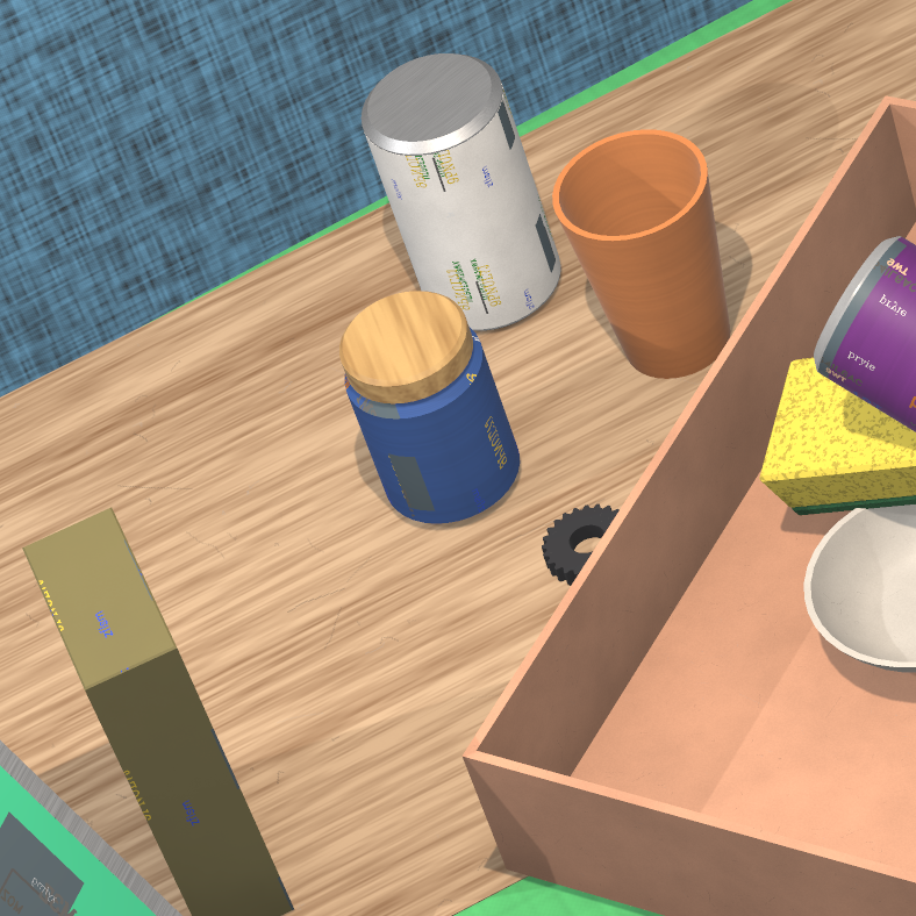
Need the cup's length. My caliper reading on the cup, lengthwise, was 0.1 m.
Using the given value, 0.1 m.

